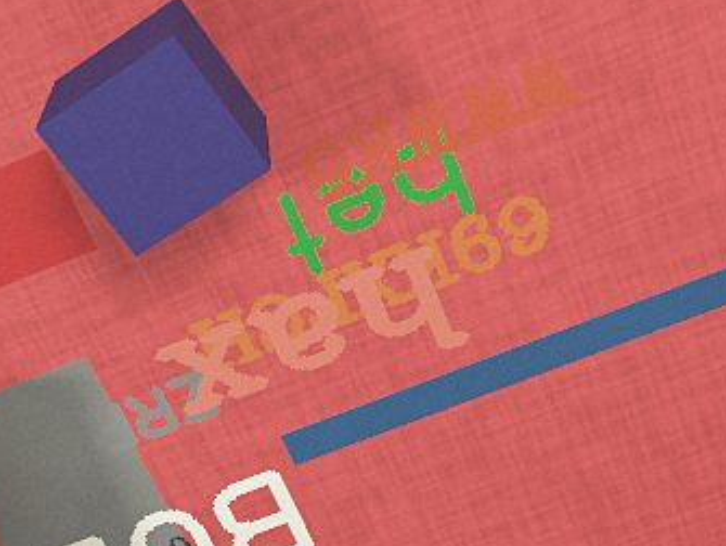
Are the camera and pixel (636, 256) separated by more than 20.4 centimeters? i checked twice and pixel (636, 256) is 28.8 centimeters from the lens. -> yes
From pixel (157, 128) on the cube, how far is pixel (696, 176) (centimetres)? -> 11.9
